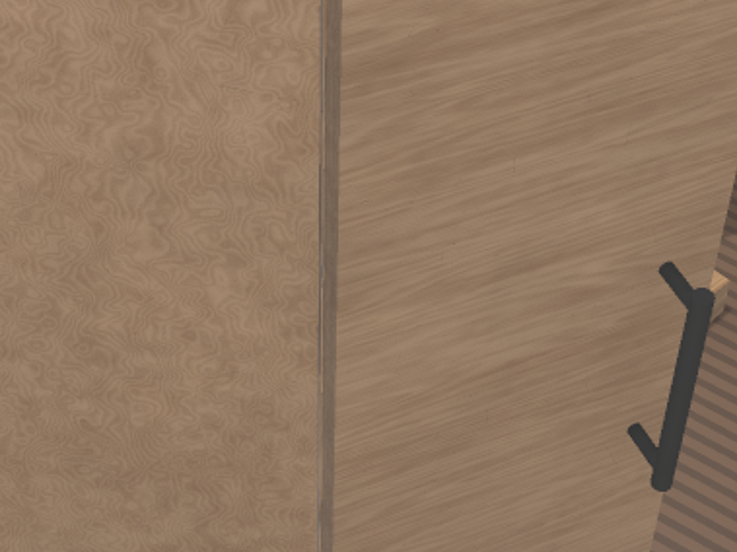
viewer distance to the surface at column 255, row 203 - 0.731 m
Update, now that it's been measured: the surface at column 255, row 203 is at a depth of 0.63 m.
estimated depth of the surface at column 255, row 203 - 0.63 m
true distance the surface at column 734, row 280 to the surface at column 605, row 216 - 0.465 m
